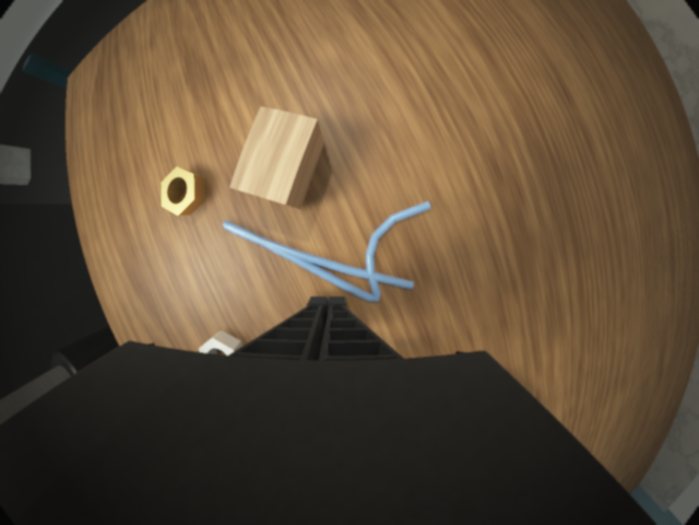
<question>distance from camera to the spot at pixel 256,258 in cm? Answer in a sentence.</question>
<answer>The depth of the spot at pixel 256,258 is 14.8 cm.</answer>
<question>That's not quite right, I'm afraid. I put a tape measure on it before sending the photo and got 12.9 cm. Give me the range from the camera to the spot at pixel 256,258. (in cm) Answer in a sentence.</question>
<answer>Along the camera's viewing axis, the spot at pixel 256,258 is 12.9 cm out.</answer>
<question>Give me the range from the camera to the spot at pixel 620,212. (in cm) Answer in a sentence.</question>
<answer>The spot at pixel 620,212 has a depth from the camera of 12.3 cm.</answer>
